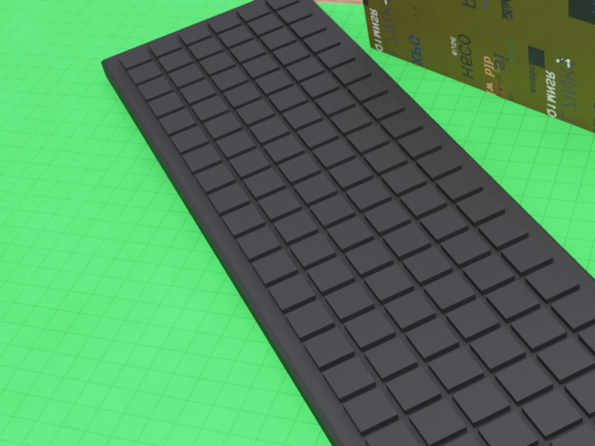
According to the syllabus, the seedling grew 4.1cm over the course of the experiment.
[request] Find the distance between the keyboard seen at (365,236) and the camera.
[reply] Around 51.1cm
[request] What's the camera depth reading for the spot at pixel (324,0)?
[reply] Around 201.1cm
